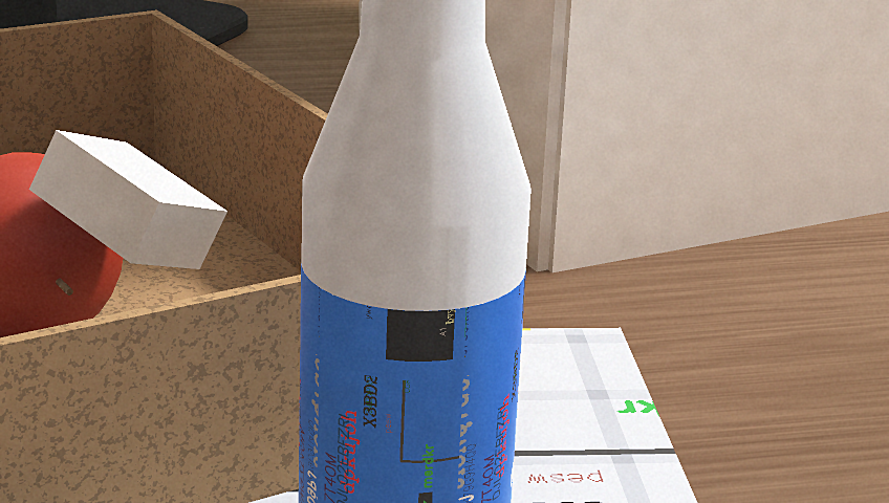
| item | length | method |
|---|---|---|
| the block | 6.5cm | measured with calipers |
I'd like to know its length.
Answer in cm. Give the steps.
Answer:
Real span = 6.5 cm, as given
There's nothing to calculate: the length is 6.5 cm.
